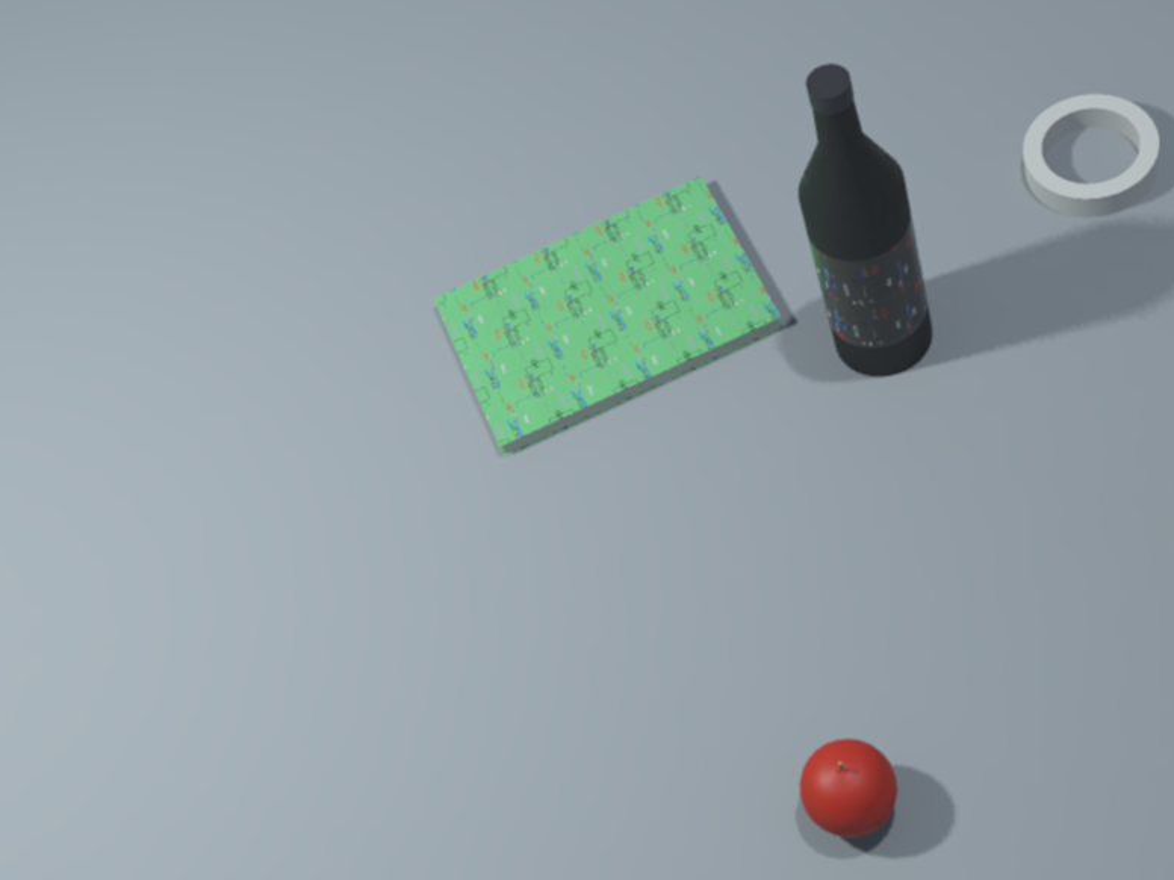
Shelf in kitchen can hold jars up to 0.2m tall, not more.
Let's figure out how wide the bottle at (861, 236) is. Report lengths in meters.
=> 0.07
